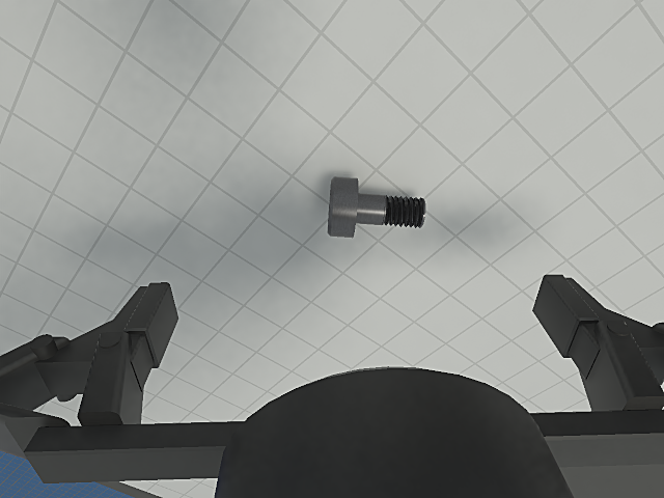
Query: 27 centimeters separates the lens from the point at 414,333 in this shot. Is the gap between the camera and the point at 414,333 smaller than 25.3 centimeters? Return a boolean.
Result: False
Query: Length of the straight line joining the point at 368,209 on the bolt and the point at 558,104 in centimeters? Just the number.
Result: 9.5
